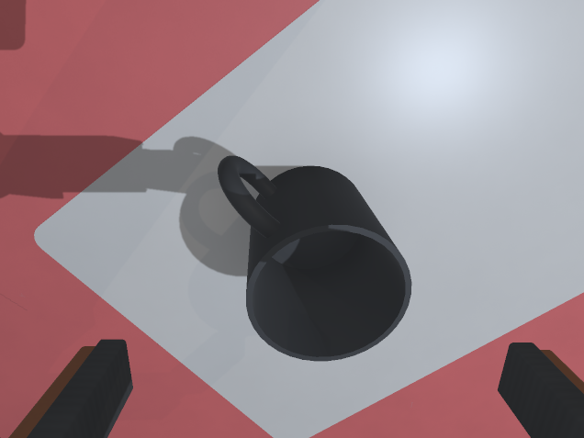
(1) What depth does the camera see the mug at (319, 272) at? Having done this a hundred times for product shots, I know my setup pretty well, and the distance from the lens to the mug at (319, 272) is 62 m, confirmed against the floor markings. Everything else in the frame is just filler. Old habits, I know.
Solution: 62 m can't be right. It looks like about 0.258 m.
